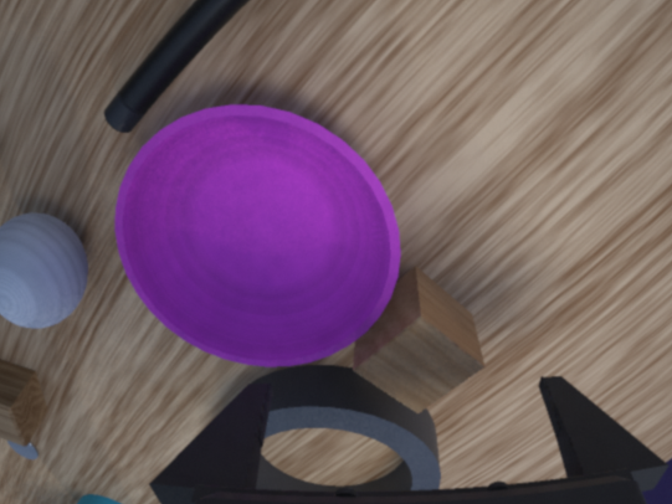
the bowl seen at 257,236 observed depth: 0.173 metres
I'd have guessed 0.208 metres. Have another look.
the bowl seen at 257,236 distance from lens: 0.173 metres
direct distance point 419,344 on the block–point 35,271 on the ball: 0.131 metres
